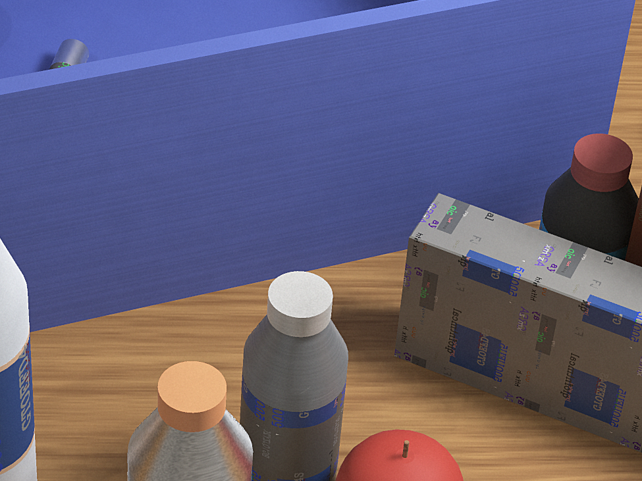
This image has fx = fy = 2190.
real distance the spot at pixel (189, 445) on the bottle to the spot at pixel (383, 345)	24 cm
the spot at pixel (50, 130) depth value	107.4 cm
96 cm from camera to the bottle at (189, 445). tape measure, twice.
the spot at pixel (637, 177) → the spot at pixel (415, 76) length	20.6 cm
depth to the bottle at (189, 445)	96 cm
